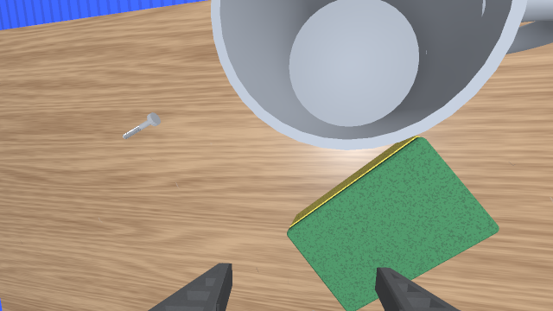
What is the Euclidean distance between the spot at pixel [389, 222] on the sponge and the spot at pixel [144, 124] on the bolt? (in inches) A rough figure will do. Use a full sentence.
The spot at pixel [389, 222] on the sponge and the spot at pixel [144, 124] on the bolt are 7 inches apart.

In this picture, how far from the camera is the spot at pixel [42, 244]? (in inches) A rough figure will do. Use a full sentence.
The distance between the lens and the spot at pixel [42, 244] is 10 inches.

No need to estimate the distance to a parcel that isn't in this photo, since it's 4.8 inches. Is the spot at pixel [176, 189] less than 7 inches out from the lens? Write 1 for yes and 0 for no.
0

